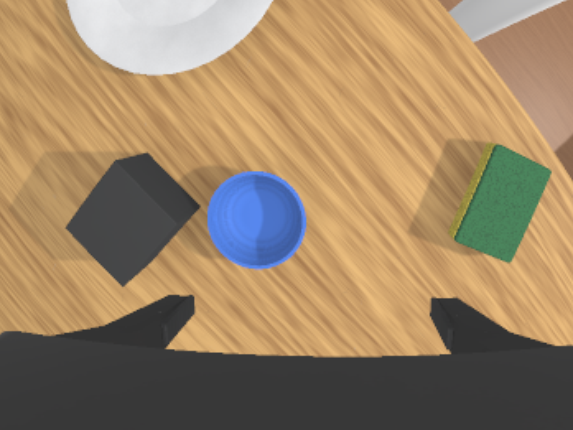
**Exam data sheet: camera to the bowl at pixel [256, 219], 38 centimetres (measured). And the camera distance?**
It's 38 centimetres away.

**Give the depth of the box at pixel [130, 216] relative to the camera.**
It's 32.6 centimetres away.

